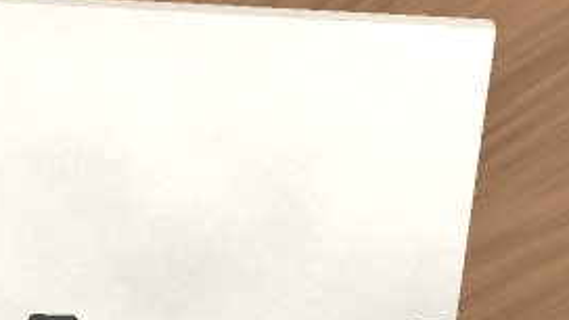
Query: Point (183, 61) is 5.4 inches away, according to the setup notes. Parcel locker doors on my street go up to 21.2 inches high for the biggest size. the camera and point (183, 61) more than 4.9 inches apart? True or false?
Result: True.
